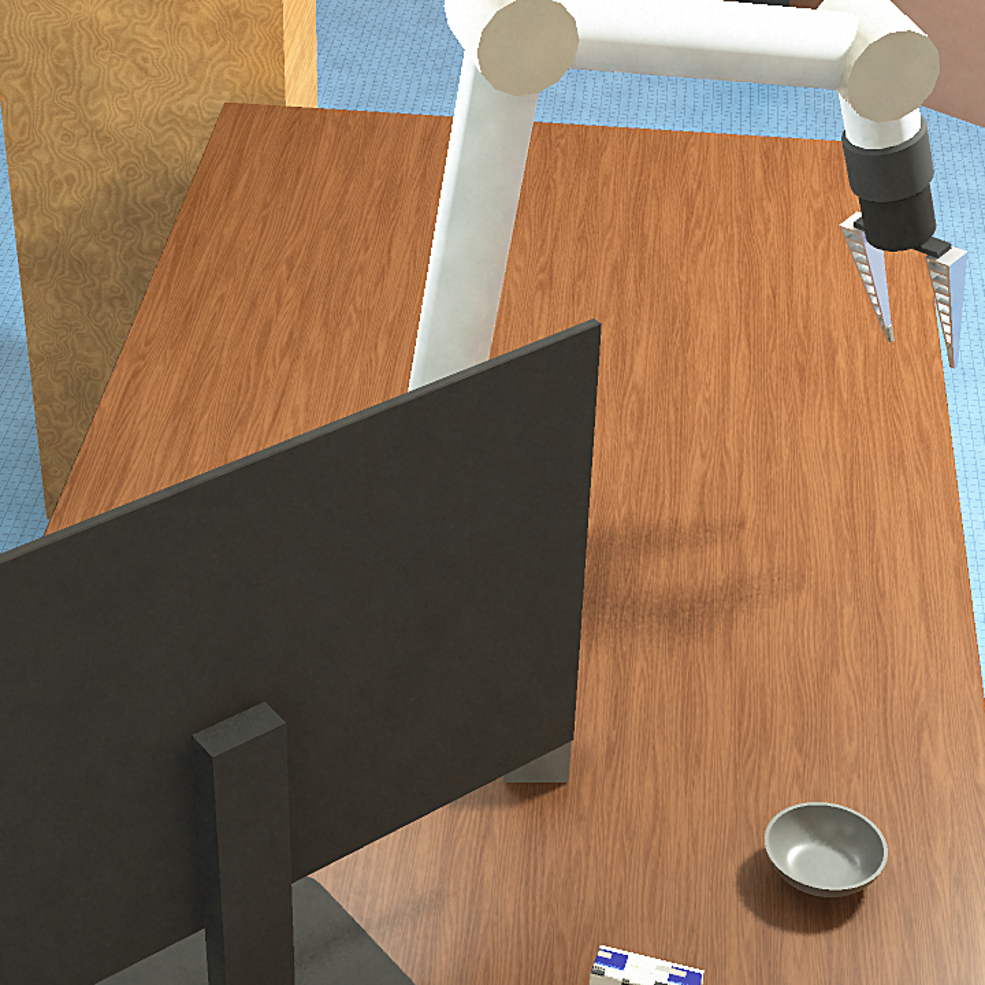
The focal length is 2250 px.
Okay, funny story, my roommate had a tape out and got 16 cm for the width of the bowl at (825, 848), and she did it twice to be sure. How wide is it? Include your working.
Physical size ≈ 16.0 cm (from the question)
Answer: 16.0 cm
